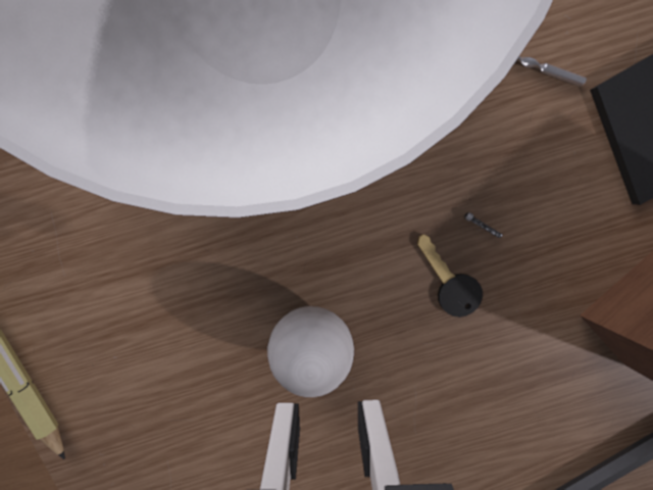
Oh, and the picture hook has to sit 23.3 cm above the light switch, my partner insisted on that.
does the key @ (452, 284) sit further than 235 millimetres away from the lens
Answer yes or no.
No

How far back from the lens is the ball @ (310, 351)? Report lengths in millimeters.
The depth is 143 millimetres.

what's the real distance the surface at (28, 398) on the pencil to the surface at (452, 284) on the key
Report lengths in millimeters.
About 247 millimetres, straight-line.

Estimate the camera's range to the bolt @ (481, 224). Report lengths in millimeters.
Close to 176 millimetres.

